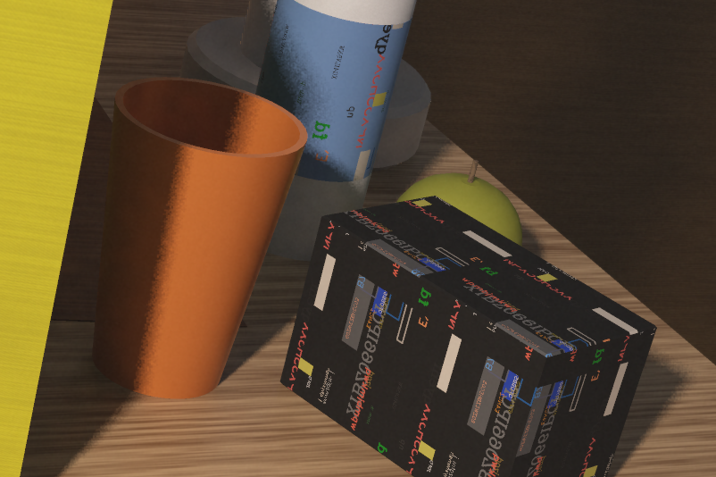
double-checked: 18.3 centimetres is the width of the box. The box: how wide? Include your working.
Real size: about 18.3 cm (from the question)
Answer: 18.3 cm
